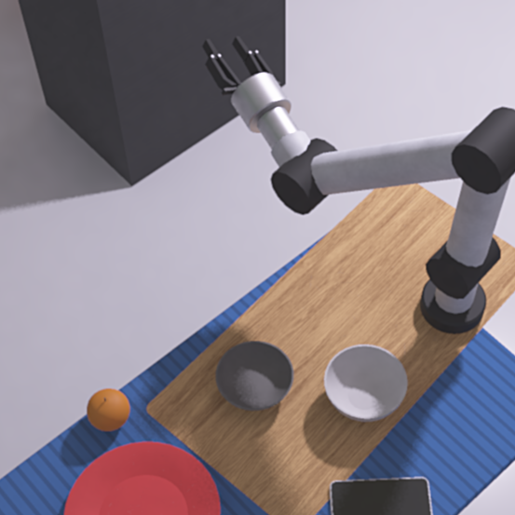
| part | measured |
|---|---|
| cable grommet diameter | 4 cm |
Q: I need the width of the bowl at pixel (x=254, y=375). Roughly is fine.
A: Width-wise, the bowl at pixel (x=254, y=375) comes in at 13 cm.
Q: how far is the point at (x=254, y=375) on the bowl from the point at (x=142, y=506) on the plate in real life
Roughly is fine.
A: A string stretched from the point at (x=142, y=506) on the plate to the point at (x=254, y=375) on the bowl would measure 29 cm.
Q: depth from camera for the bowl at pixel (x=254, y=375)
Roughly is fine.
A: The bowl at pixel (x=254, y=375) is at a depth of 185 cm.
